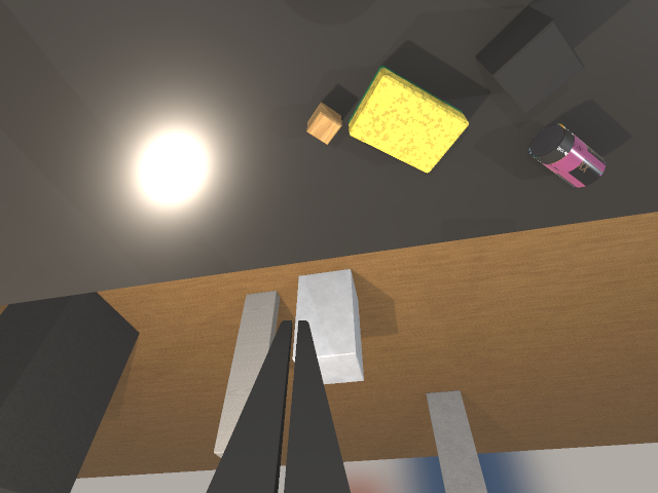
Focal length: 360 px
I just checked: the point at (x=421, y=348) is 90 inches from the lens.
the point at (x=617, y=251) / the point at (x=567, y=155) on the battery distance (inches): 70
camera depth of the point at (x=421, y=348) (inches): 90
